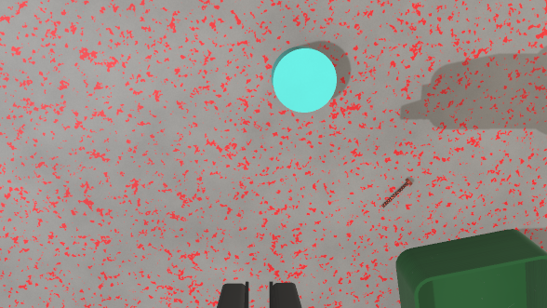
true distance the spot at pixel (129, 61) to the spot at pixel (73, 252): 5.6 inches
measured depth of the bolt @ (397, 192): 13 inches
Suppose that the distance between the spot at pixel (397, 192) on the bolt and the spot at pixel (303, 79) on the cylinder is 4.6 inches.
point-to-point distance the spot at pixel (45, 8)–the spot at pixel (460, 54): 11.1 inches
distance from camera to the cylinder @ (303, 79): 11.8 inches
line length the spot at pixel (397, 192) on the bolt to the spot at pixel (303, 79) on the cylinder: 4.6 inches
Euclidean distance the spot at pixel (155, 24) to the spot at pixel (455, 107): 8.6 inches
